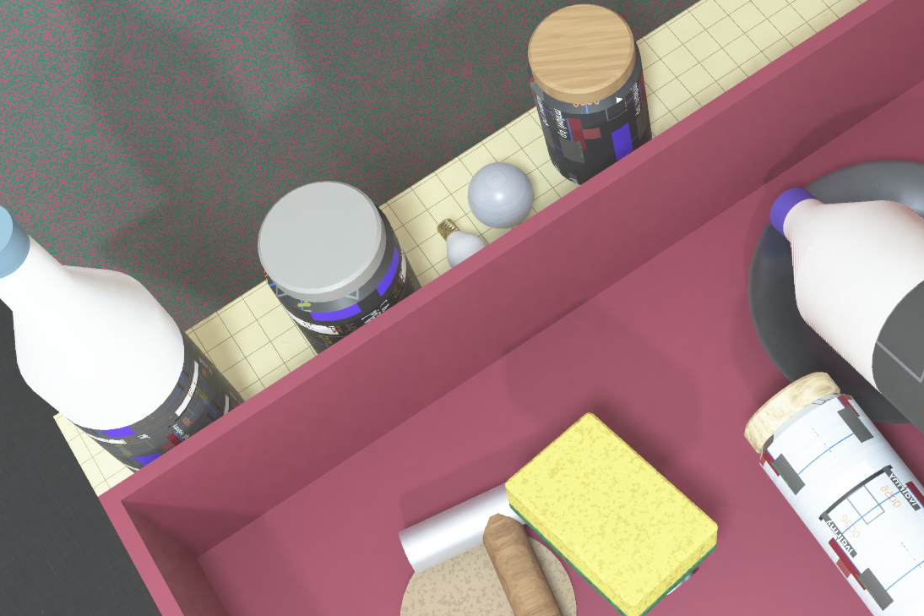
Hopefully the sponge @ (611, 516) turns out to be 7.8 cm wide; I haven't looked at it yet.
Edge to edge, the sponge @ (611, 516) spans 6.7 cm.
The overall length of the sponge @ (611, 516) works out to 10.1 cm.
